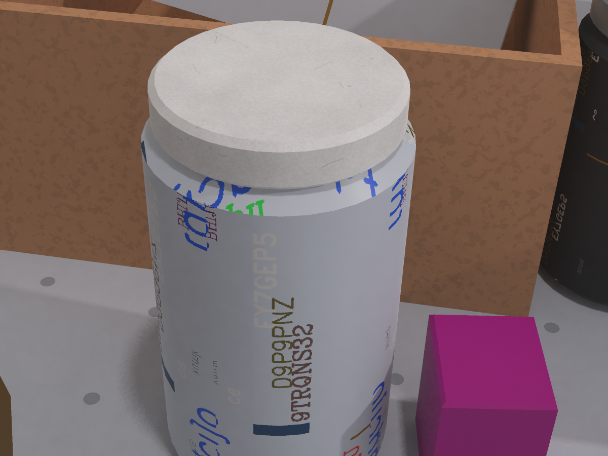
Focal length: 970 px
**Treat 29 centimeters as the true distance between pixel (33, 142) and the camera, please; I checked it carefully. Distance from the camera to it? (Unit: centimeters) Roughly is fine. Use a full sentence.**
The distance between the lens and pixel (33, 142) is 29 centimeters.

